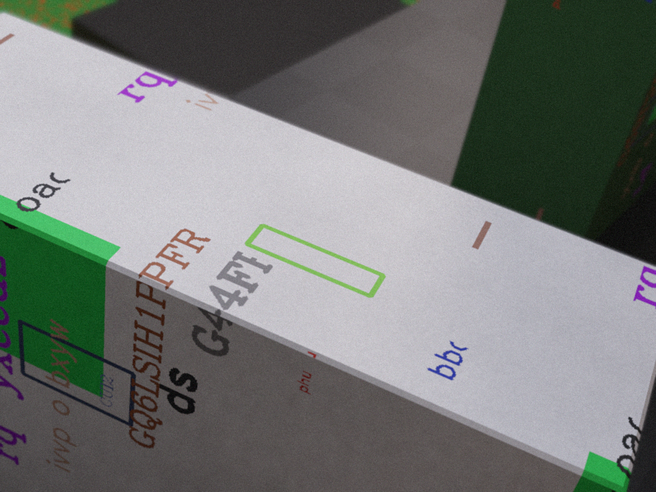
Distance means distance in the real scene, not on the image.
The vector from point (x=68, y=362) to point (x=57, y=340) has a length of 6 mm.
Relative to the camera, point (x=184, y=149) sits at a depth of 213 mm.
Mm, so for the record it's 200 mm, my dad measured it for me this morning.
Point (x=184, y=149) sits 200 mm from the camera.
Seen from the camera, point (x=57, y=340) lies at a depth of 191 mm.
